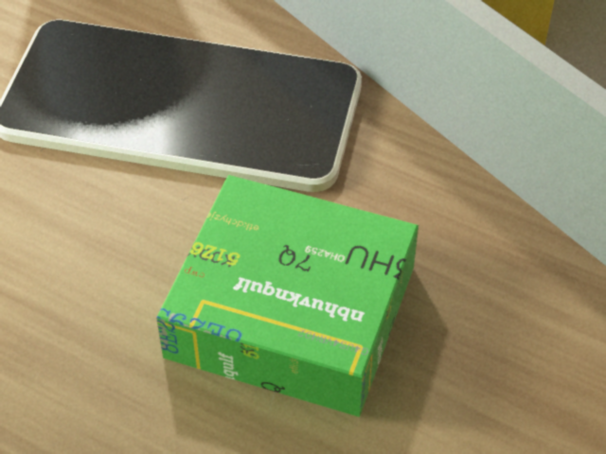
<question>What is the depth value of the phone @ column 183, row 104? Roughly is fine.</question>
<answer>57 cm</answer>
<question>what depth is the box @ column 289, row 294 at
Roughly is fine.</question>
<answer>48 cm</answer>
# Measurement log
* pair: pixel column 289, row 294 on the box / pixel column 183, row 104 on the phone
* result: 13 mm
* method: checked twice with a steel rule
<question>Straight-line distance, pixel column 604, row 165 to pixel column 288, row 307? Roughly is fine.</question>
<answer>14 cm</answer>
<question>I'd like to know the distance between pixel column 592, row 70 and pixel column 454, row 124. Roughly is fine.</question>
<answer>8 cm</answer>
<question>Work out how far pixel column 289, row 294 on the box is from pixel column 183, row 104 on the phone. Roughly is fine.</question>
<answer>I think there's been a mix-up: it looks like 13 cm, not 13 mm.</answer>
